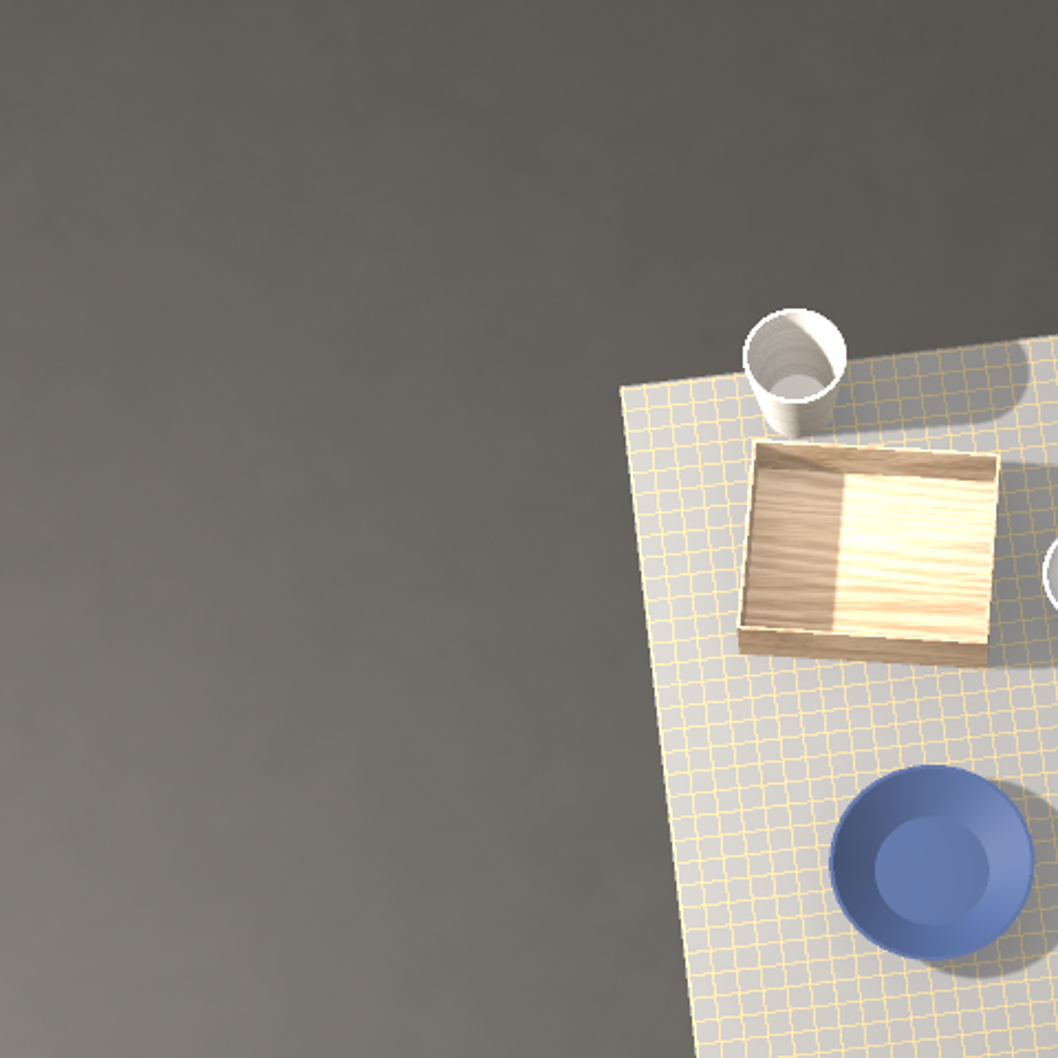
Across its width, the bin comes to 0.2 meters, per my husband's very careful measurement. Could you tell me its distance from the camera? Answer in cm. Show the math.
Physical span = 20.0 cm (given)
Opposite edges: (746, 546), (992, 561)
Span in the image = √((992 − 746)² + (561 − 546)²) = 246 px
Focal length ≈ 4990 px
Distance = focal length × physical span / span in the image = 4990 × 20.0 / 246 = 405.7 cm
